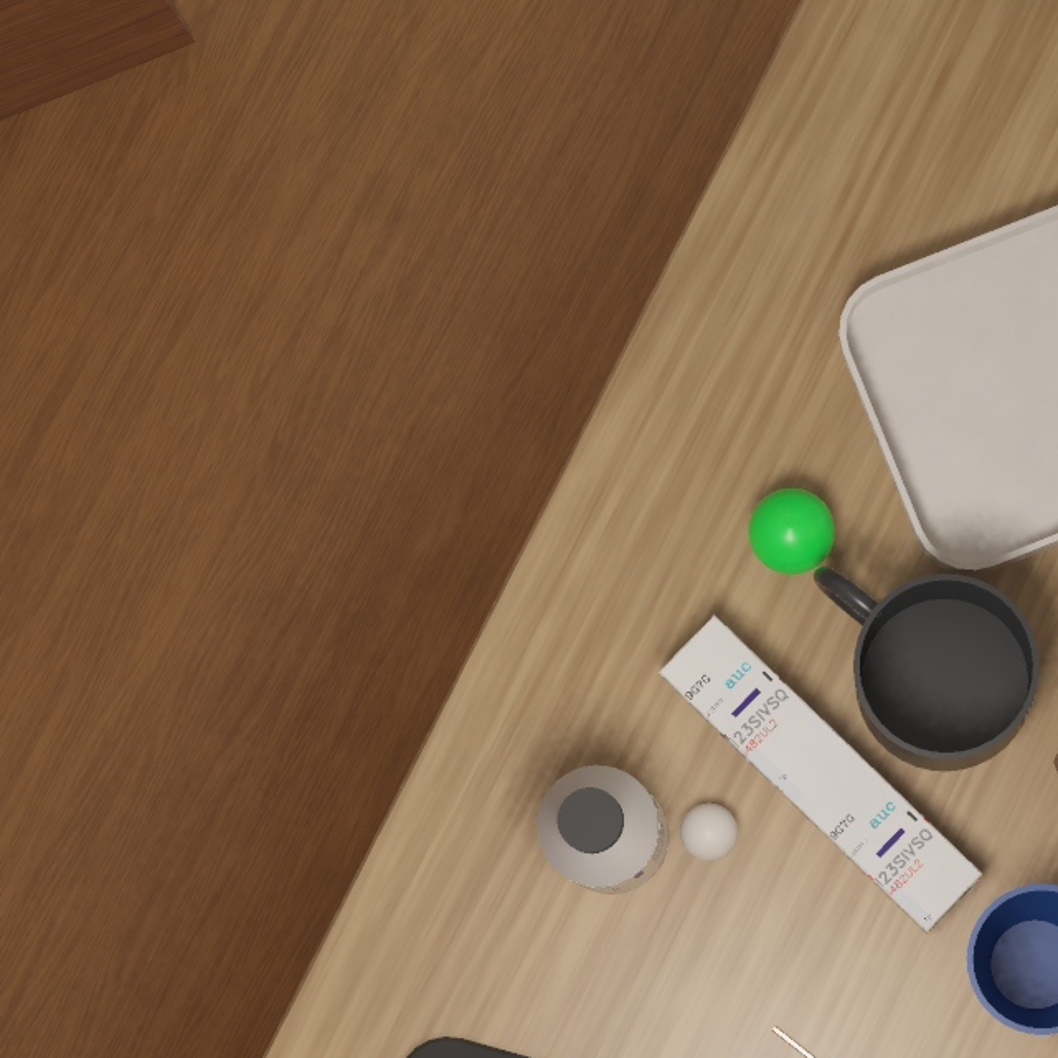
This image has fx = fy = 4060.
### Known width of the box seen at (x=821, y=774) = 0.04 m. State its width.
0.04 m

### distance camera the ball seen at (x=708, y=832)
approximately 2.02 m

